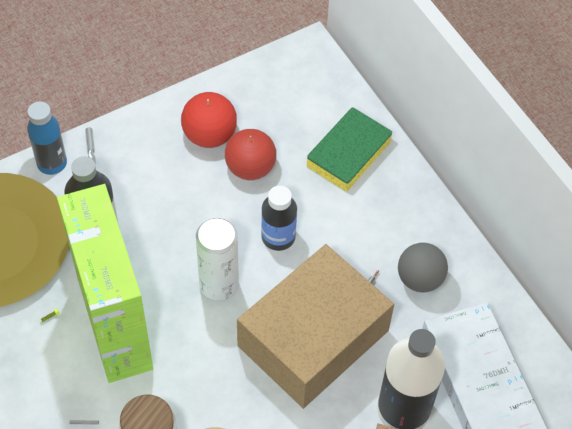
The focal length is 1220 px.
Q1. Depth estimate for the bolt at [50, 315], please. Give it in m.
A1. 1.61

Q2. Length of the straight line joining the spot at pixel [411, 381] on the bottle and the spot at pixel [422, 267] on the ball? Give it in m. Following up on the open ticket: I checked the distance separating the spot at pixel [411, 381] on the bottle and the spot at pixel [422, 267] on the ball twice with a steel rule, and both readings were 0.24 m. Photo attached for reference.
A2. 0.24

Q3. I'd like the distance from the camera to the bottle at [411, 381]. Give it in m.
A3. 1.55

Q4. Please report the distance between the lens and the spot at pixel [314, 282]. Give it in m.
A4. 1.7

